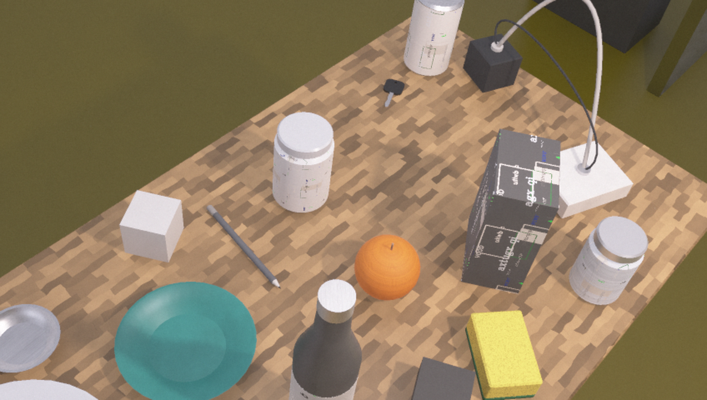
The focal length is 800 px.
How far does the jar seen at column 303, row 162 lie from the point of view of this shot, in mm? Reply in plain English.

Seen from the camera, the jar seen at column 303, row 162 lies at a depth of 893 mm.

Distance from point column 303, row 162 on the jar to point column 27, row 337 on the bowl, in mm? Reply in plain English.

Measured point to point, point column 27, row 337 on the bowl and point column 303, row 162 on the jar are 342 mm apart.

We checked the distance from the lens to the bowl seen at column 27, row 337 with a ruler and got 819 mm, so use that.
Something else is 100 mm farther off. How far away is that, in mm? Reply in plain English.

Going by the figure you gave, it's 919 mm.

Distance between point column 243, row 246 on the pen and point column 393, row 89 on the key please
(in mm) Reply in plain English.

Point column 243, row 246 on the pen and point column 393, row 89 on the key are 343 mm apart.

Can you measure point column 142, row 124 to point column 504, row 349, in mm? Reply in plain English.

Measured point to point, point column 142, row 124 and point column 504, row 349 are 1443 mm apart.

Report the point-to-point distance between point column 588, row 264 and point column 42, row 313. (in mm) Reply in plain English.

Taking depth into account, point column 588, row 264 and point column 42, row 313 are 589 mm apart.

